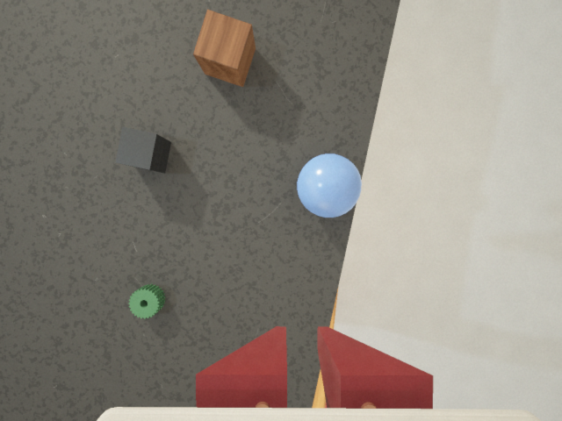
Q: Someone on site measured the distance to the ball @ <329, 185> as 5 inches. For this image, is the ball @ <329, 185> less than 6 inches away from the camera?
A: yes
